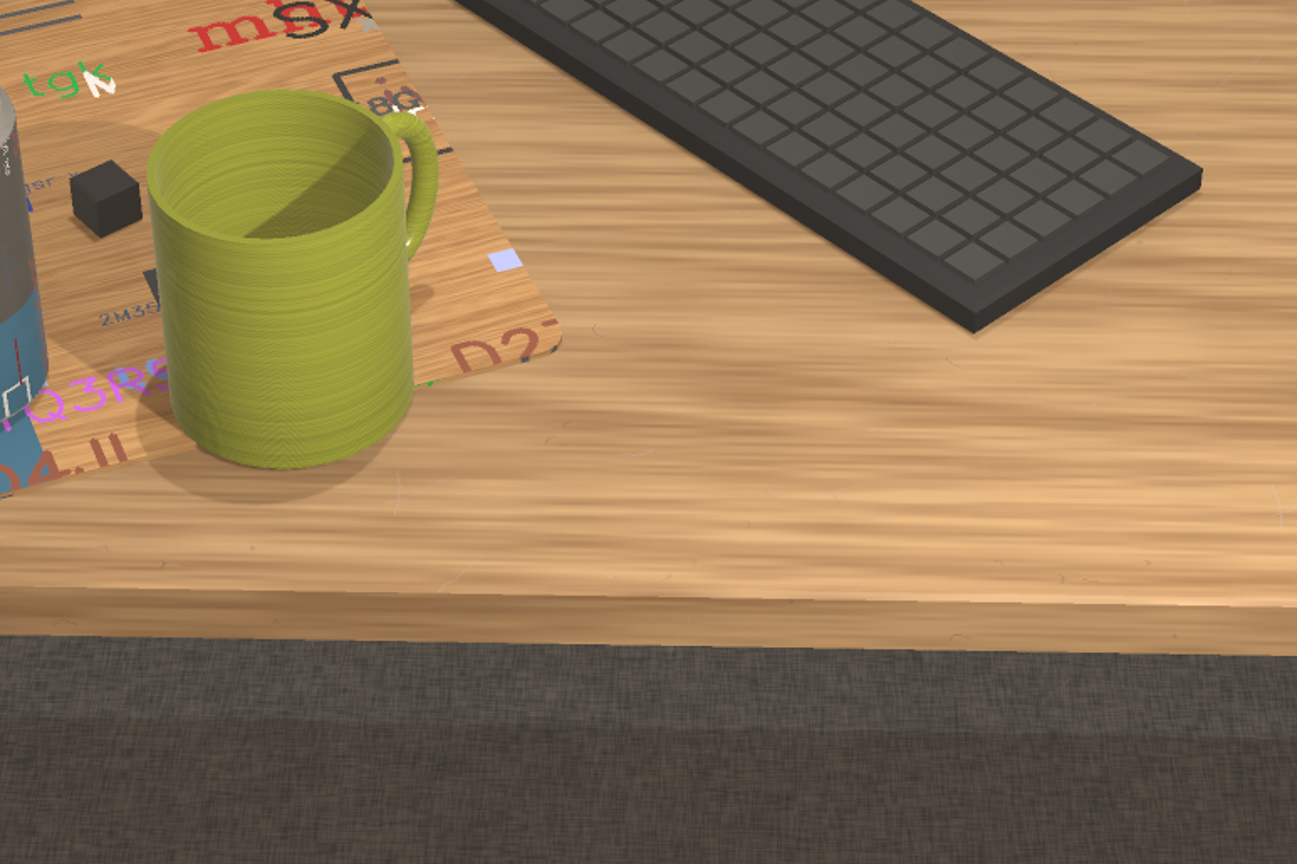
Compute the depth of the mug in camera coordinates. 1.182 m
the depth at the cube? 1.321 m
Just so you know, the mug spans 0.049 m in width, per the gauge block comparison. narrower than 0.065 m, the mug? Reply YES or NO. YES
